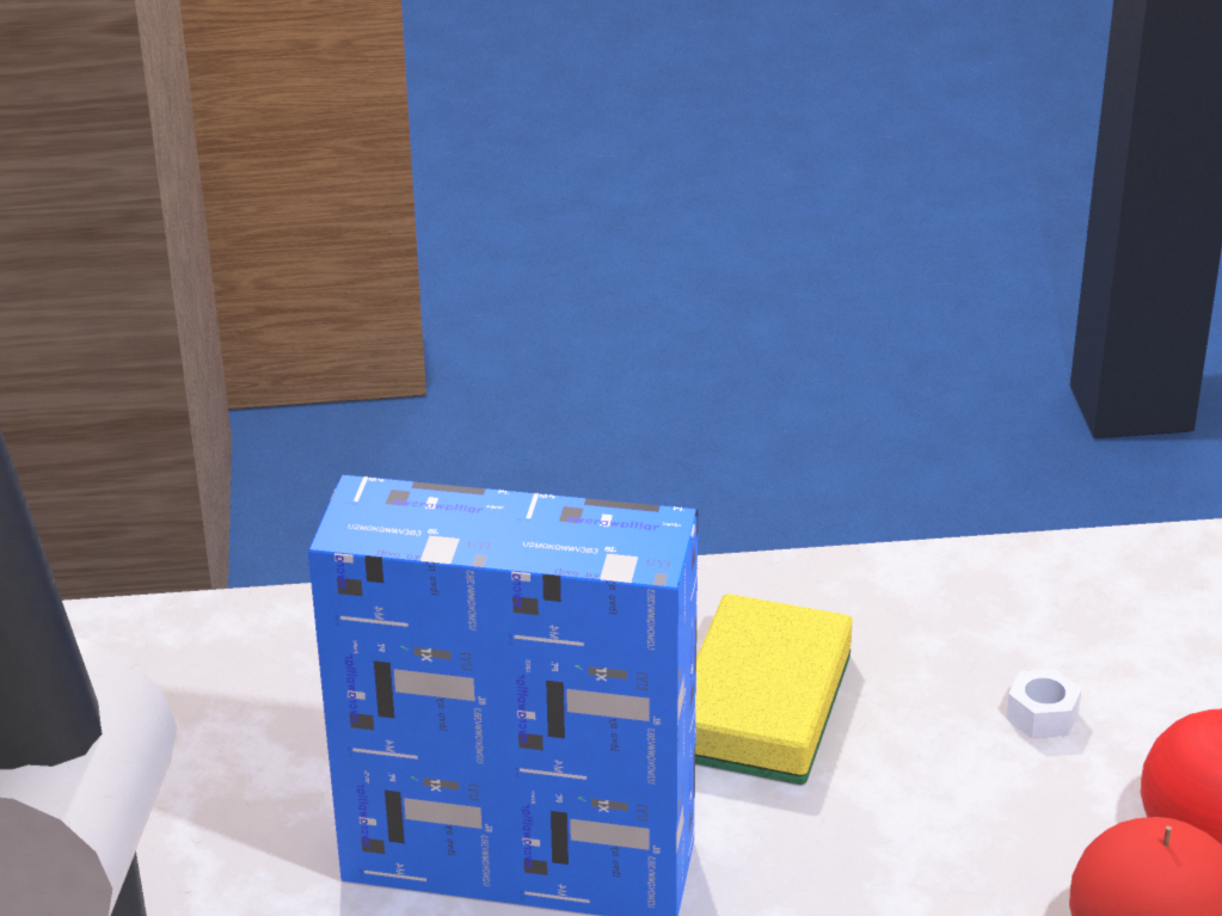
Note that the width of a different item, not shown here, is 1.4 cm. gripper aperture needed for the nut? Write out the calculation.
Depth: about 129.6 cm
Endpoints: (1008, 699), (1079, 707)
Span in pixels = sqrt((1079 - 1008)^2 + (707 - 699)^2) = 71 px
Focal length: about 2570 px
True span = depth * span in pixels / focal length = 129.6 * 71 / 2570 = 3.6 cm
